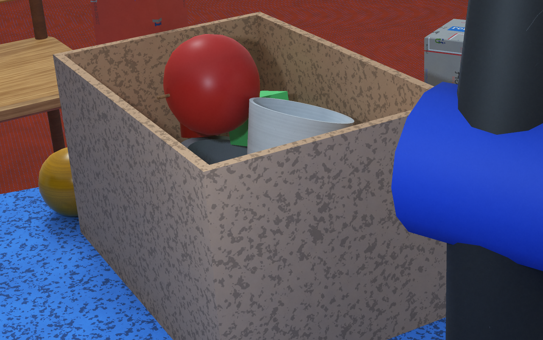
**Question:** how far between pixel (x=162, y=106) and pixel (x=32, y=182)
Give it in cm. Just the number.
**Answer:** 183.1

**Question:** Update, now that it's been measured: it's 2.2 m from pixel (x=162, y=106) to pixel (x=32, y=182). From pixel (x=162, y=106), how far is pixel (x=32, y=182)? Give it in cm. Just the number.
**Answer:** 220

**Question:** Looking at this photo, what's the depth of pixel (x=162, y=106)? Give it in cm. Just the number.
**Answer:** 109.1

